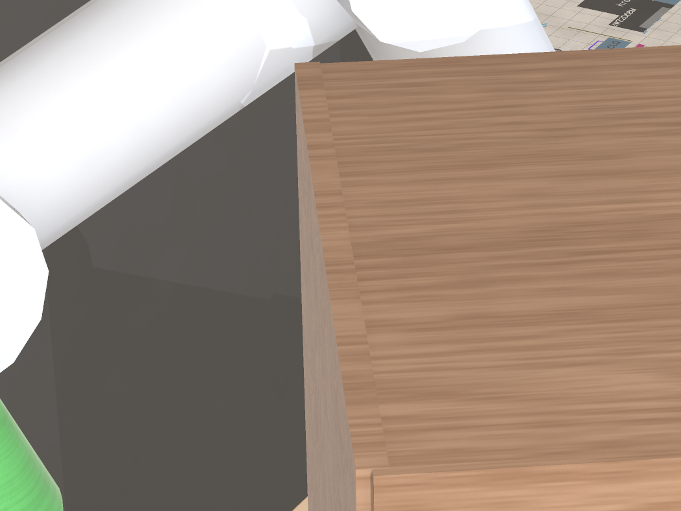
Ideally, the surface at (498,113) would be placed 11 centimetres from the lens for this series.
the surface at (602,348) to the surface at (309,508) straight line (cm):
30
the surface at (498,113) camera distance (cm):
98
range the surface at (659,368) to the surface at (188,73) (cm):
30
